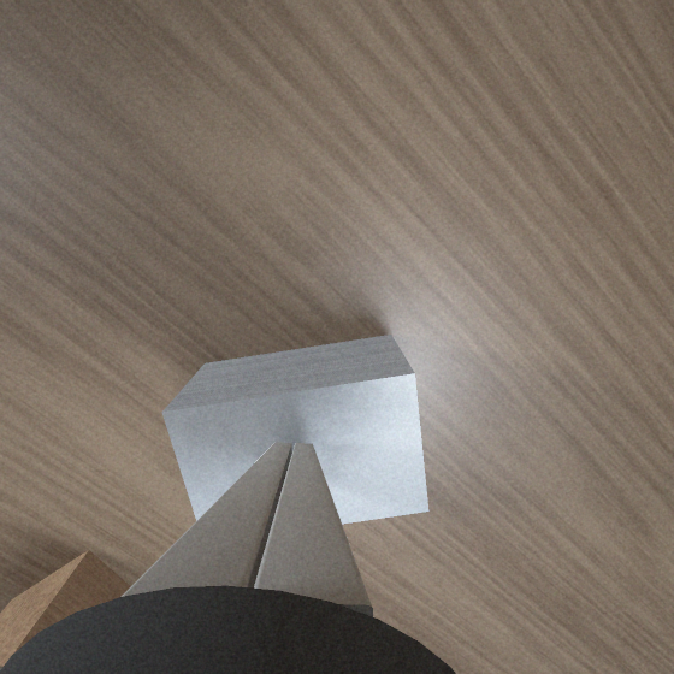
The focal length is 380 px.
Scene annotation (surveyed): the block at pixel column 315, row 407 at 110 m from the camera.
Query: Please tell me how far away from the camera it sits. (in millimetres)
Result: About 107 millimeters, going by the photo. Is 110 m a typo?
